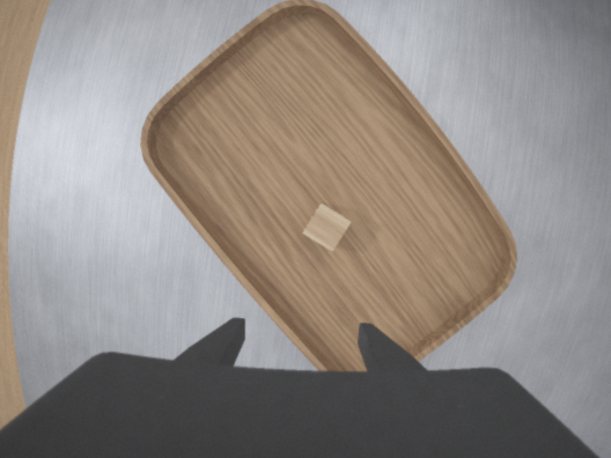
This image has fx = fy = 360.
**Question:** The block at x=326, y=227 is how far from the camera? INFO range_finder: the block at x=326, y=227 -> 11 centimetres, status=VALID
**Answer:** 11 centimetres

